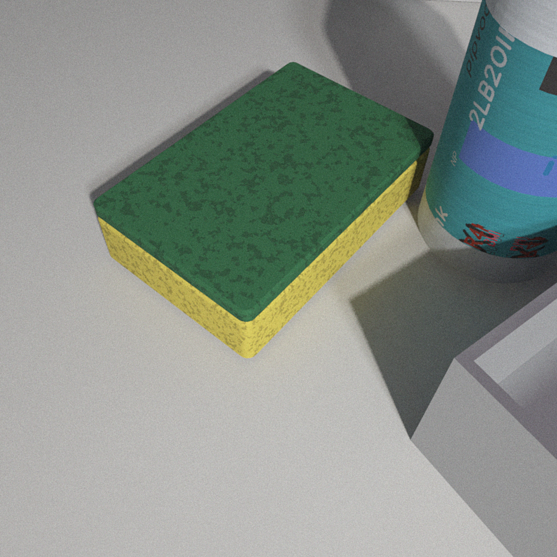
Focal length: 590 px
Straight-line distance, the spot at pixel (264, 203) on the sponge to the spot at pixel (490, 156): 73 millimetres.
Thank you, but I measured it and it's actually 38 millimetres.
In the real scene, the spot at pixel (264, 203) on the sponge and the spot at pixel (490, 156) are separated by 38 millimetres, point to point.
